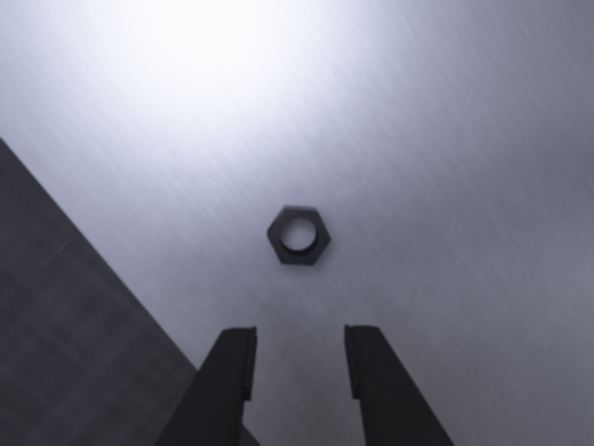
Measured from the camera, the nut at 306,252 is 12.8 cm away.
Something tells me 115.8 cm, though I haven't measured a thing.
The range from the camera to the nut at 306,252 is 12.8 cm.
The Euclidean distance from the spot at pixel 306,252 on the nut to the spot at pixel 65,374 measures 8.5 cm.
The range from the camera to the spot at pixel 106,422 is 14.1 cm.
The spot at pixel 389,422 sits 7.4 cm from the camera.
